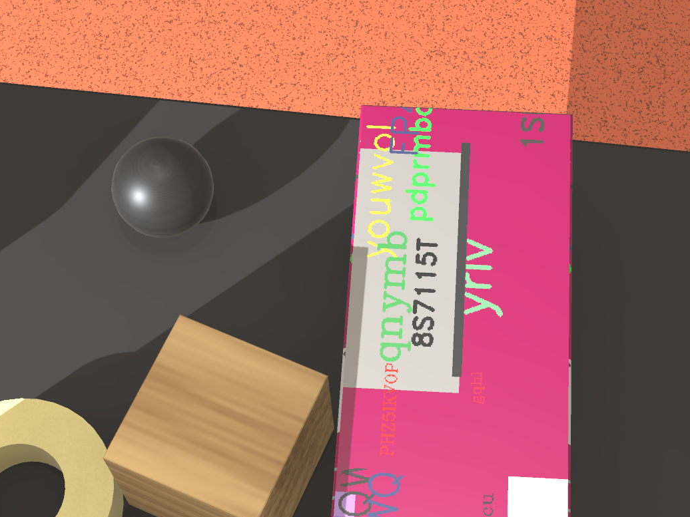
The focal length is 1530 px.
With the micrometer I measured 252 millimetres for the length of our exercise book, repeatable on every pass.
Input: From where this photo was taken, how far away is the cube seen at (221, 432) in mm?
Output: 464
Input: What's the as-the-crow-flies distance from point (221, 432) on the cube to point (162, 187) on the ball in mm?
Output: 98
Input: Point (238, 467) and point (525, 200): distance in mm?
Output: 119
